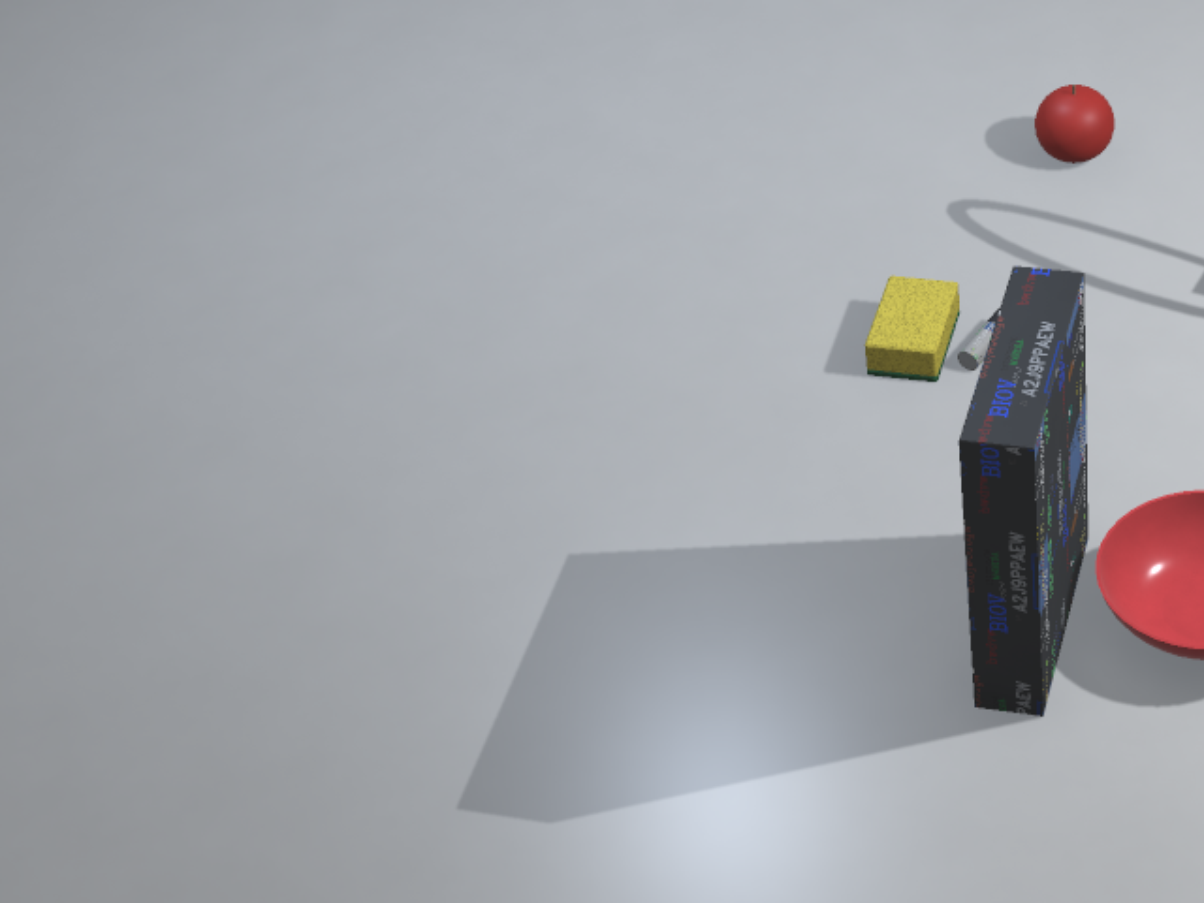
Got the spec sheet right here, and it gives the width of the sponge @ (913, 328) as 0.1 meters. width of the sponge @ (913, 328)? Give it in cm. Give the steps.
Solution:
Physical span = 10.0 cm (your figure)
No estimate is needed, so the answer is 10.0 cm.
